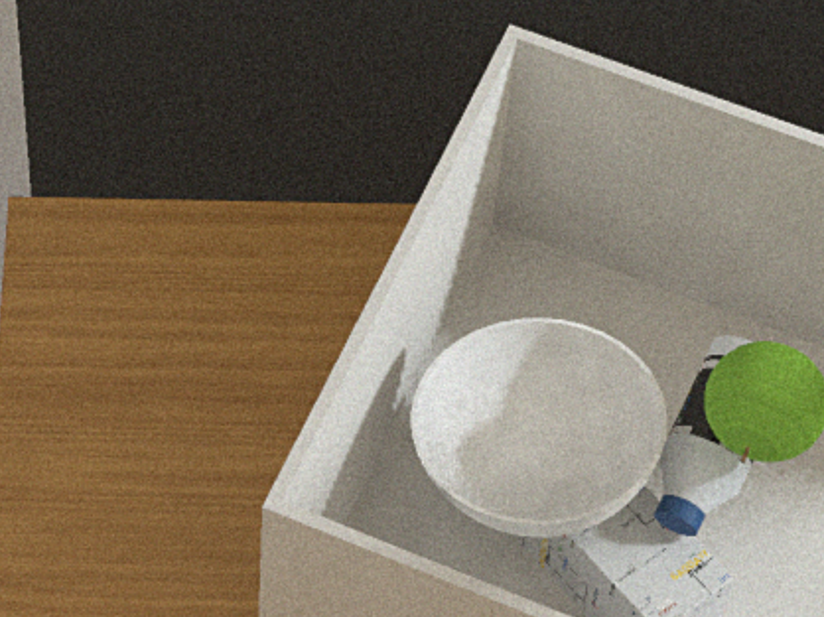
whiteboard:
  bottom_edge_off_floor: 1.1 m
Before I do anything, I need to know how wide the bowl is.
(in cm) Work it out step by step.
Depth ~ 200.8 cm
Edge pixels: (455, 341), (622, 508)
Span in the image = sqrt((622 - 455)**2 + (508 - 341)**2) = 236 px
Focal length ~ 3120 px
True span = depth * span in the image / focal length = 200.8 * 236 / 3120 = 15.2 cm
